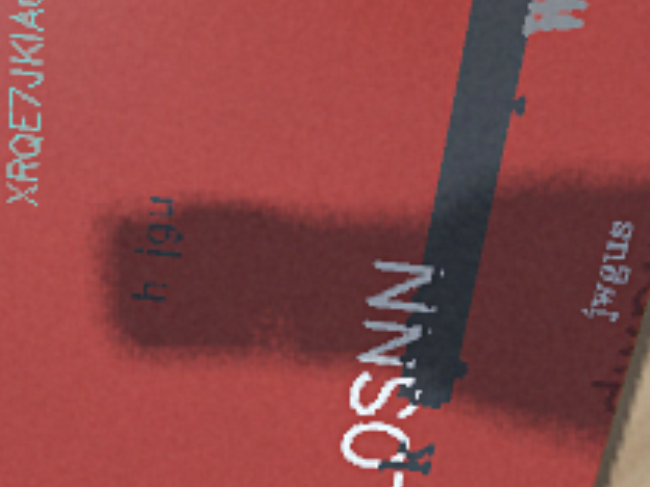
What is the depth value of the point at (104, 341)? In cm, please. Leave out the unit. 15.9
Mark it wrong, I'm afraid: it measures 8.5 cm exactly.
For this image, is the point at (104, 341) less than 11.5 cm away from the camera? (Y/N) Y
